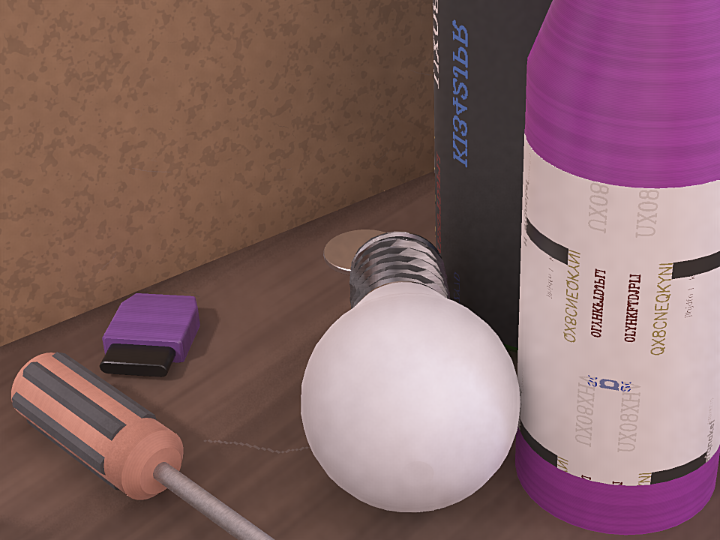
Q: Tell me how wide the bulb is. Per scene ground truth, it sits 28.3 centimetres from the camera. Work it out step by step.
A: Distance = 28.3 cm (as stated)
Endpoints: (310, 444), (484, 322)
Apparent size = √((484 - 310)² + (444 - 322)²) = 213 px
Focal length ≈ 1310 px
Real size = distance · apparent size / focal length = 28.3 · 213 / 1310 = 4.6 cm
